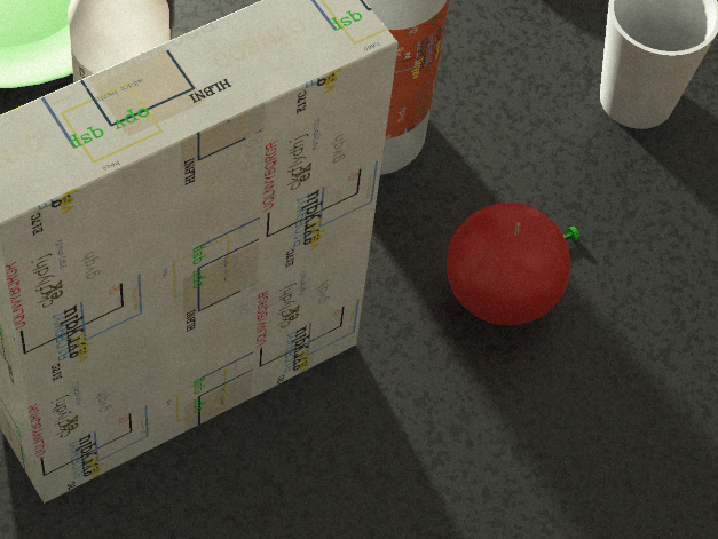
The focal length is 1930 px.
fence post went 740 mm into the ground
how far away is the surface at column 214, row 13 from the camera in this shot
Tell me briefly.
I'd say 1316 mm.
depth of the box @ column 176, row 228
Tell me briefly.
954 mm.
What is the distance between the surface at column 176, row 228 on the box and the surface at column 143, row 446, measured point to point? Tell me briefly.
Straight line: 219 mm.
